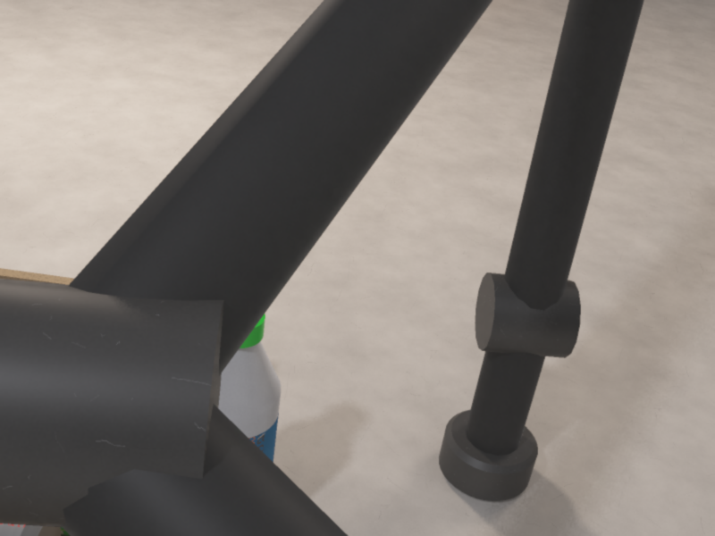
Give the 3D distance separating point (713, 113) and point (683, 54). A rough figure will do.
Roughly 31 centimeters in a straight line.
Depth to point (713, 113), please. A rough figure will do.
It's roughly 147 centimeters from the lens.
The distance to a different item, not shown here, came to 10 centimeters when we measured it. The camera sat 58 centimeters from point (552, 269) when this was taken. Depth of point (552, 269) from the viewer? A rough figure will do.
58 centimeters, as you mentioned.
